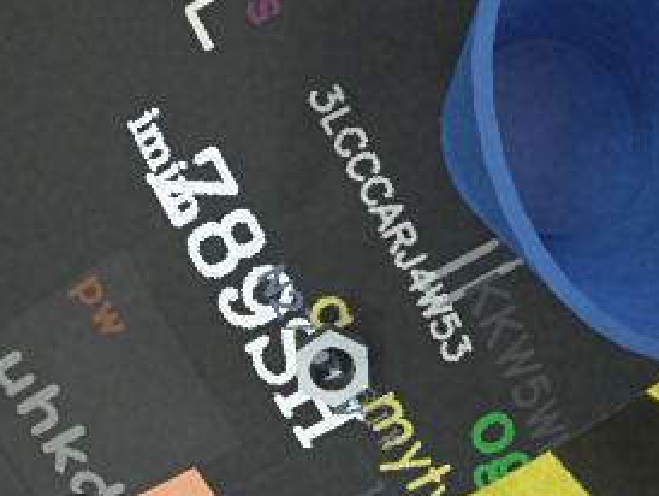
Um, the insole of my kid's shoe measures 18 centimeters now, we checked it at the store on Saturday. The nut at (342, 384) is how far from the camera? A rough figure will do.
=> about 16 centimeters
